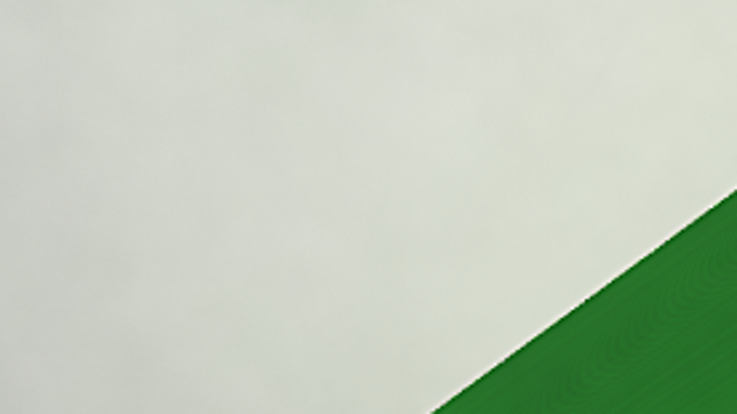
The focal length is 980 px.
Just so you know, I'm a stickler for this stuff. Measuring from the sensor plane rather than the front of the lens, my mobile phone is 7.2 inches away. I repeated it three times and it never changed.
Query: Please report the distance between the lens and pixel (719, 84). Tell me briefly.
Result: It's roughly 17.1 inches from the lens.
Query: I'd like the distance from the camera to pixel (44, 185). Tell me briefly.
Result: 17.4 inches, roughly.
